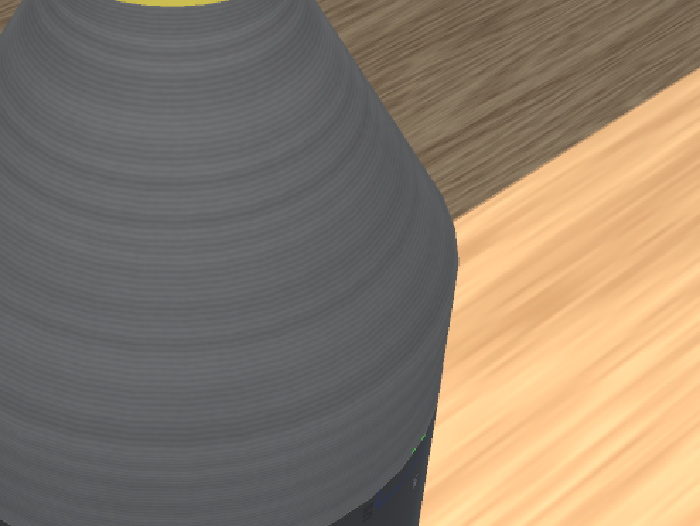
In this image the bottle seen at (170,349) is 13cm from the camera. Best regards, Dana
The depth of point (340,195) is 13.4cm.
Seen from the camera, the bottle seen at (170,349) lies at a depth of 13cm.
